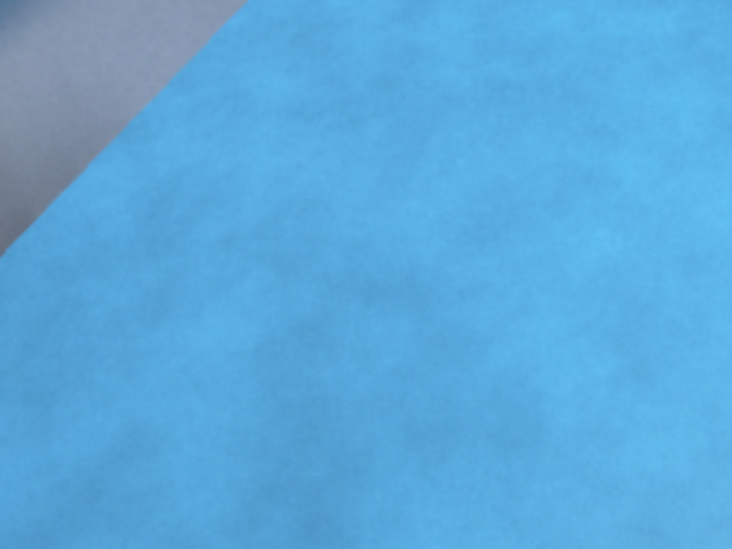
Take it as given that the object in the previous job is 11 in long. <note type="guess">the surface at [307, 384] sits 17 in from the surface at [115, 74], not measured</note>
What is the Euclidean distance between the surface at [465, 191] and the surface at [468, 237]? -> 1.2 in
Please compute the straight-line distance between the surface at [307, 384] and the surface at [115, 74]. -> 15.1 in
